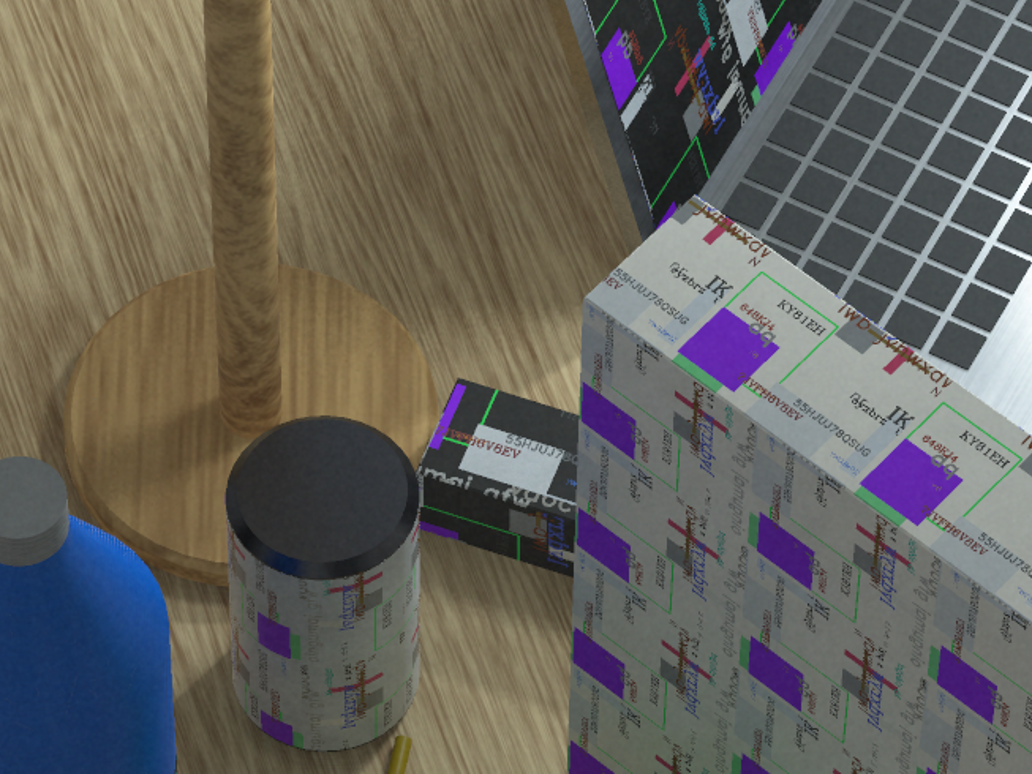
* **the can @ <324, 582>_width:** 6 centimeters
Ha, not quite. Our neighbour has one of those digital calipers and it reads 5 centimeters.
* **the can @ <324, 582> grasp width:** 5 centimeters
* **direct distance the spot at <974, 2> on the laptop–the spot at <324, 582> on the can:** 32 centimeters
